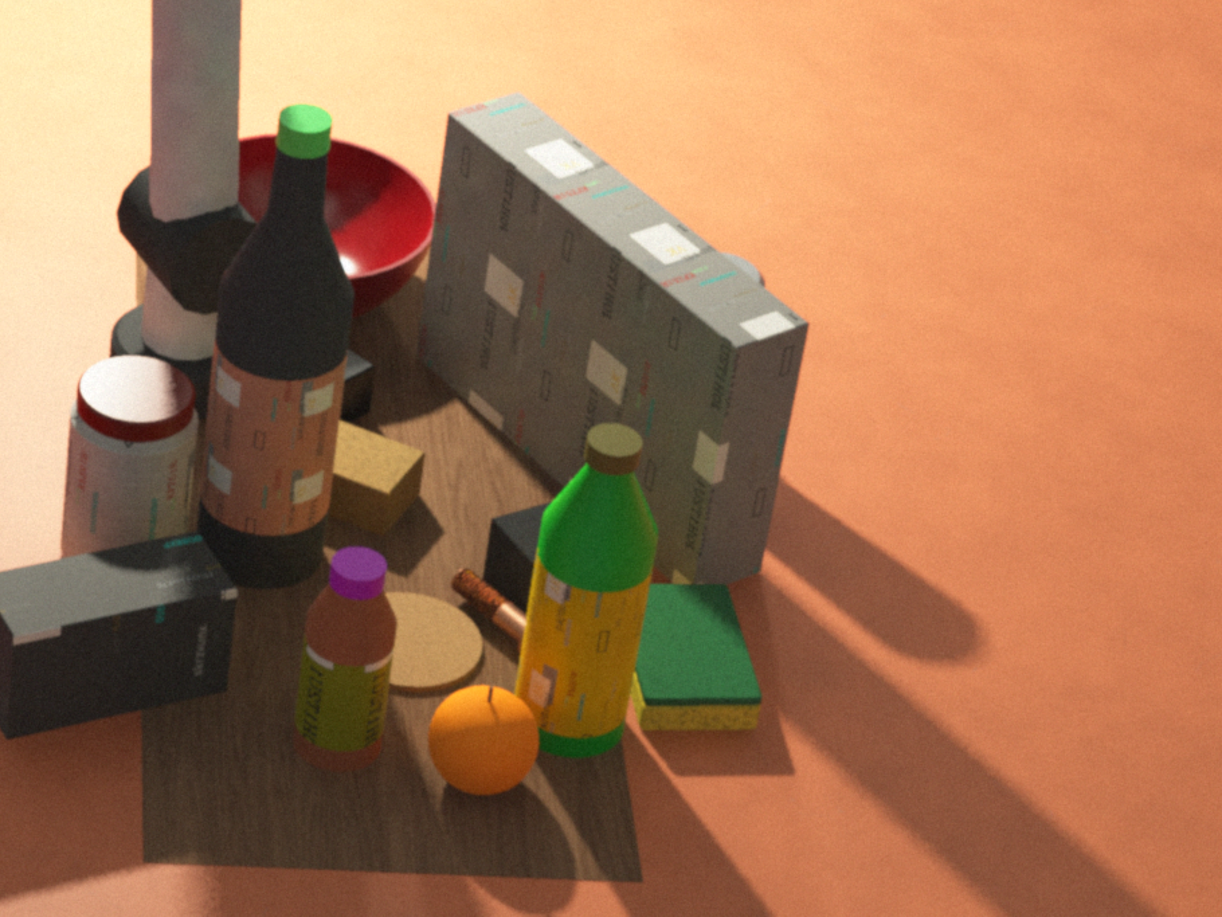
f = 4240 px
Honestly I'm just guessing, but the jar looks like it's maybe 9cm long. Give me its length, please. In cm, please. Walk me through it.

Depth ≈ 243.2 cm
Edge pixels: (124, 544), (138, 357)
Size in pixels = √((138 − 124)² + (544 − 357)²) = 188 px
Real size = depth × size in pixels ÷ focal length = 243.2 × 188 ÷ 4240 = 10.8 cm
